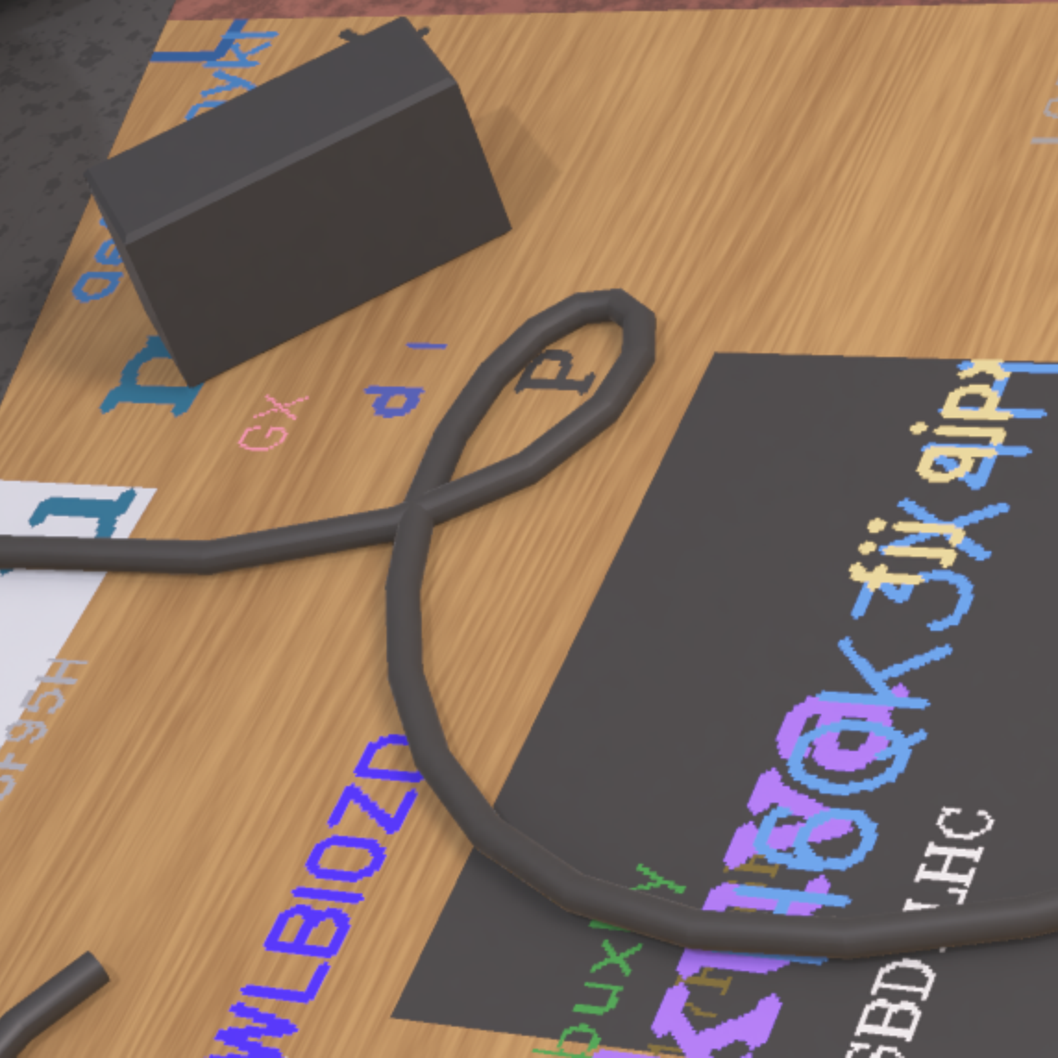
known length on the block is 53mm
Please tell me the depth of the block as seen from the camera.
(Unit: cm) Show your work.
Actual size ≈ 5.3 cm, as given
Edge pixels: (131, 282), (470, 117)
Apparent size = sqrt((470 - 131)^2 + (282 - 117)^2) = 377 px
Focal length ≈ 3890 px
Distance = focal length * actual size / apparent size = 3890 * 5.3 / 377 = 54.7 cm
